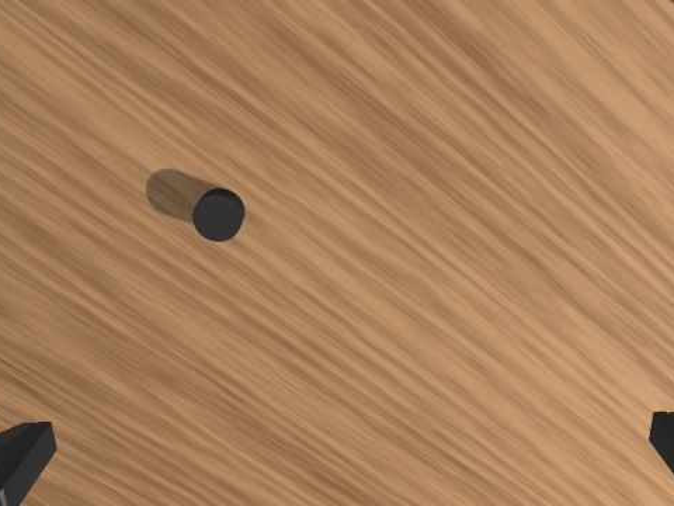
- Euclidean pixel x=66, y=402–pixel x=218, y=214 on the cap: 17.3 centimetres.
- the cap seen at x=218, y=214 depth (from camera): 35.2 centimetres.
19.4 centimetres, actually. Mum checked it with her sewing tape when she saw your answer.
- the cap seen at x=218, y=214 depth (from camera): 19.4 centimetres.
